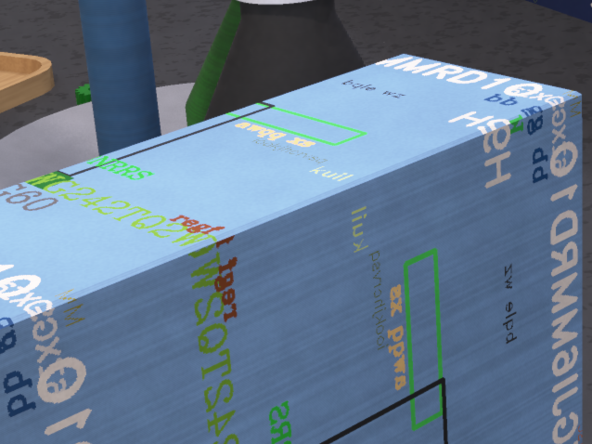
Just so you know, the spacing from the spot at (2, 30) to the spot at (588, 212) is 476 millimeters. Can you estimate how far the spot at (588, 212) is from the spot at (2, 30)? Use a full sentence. The 3D distance between the spot at (2, 30) and the spot at (588, 212) comes to 476 millimeters.
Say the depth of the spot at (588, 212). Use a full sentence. Measured from the camera, the spot at (588, 212) is 580 millimeters away.
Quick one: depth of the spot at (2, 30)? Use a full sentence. The camera sees the spot at (2, 30) at a depth of 928 millimeters.
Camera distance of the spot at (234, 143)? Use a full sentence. The spot at (234, 143) sits 263 millimeters from the camera.
